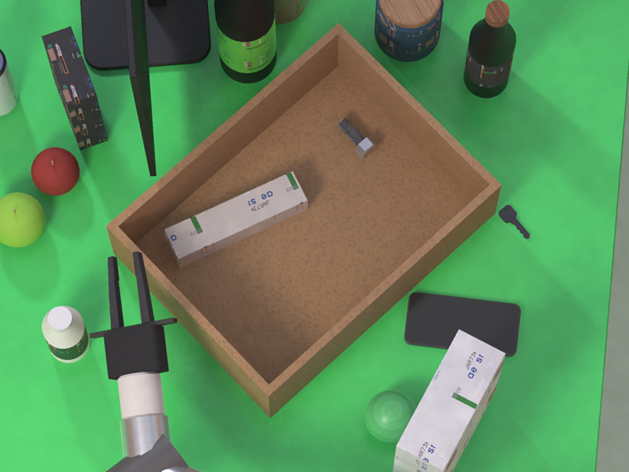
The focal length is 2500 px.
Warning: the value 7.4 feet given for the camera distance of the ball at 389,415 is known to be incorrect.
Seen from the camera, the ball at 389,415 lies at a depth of 10.2 feet.
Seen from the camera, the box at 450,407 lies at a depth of 9.8 feet.
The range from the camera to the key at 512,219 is 10.7 feet.
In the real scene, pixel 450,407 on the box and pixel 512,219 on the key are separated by 1.2 feet, point to point.
